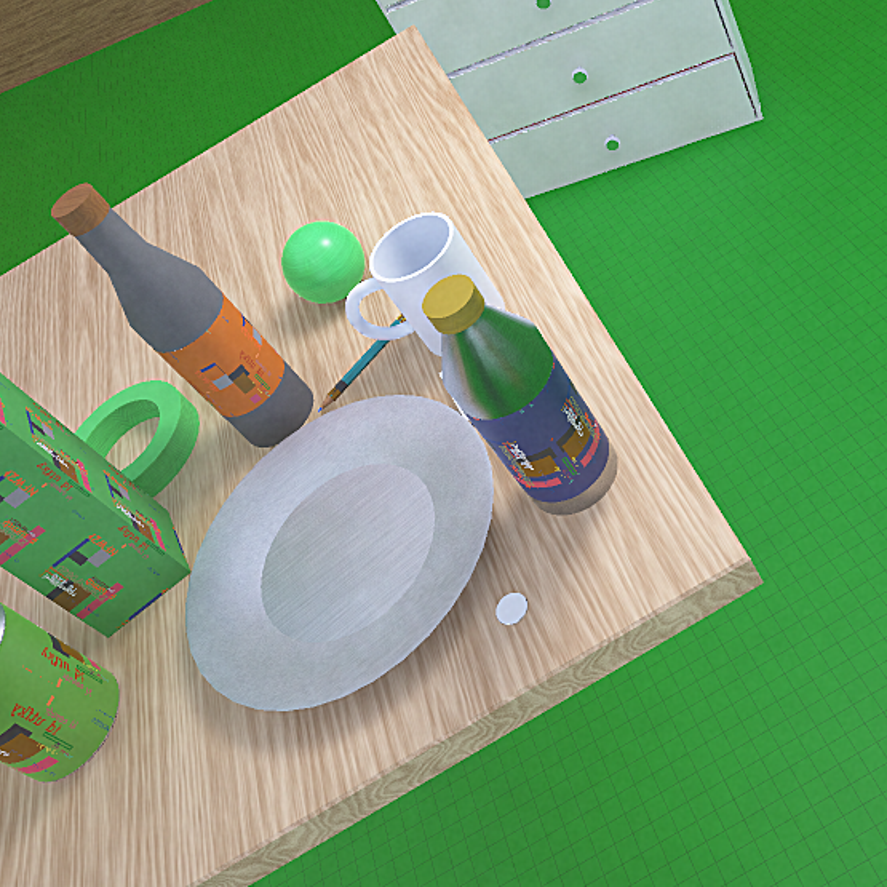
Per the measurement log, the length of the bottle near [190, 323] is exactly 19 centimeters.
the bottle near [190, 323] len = 19 centimeters
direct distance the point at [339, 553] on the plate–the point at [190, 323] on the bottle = 15 centimeters
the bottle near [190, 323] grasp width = 5 centimeters
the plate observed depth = 56 centimeters
